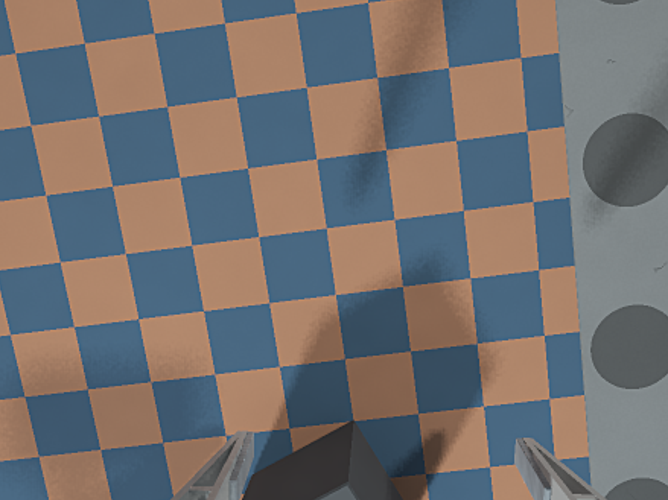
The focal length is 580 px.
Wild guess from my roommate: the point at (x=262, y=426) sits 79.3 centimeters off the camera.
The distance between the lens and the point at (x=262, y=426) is 19 centimeters.
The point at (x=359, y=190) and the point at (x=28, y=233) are 10.5 centimeters apart.
